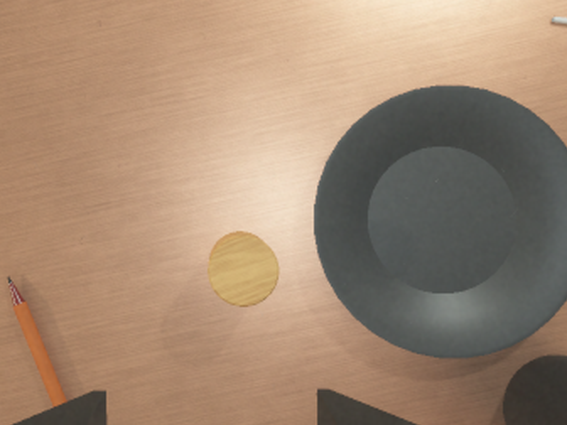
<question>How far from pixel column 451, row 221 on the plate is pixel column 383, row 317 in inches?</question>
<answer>2.7</answer>
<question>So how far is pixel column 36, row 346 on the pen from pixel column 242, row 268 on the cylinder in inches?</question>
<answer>5.2</answer>
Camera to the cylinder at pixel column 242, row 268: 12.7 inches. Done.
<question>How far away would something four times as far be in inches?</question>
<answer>50.8</answer>
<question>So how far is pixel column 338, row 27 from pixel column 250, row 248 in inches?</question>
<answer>5.8</answer>
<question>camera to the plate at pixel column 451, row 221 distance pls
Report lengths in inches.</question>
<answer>14.8</answer>
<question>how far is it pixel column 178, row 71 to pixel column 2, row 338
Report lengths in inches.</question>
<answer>7.5</answer>
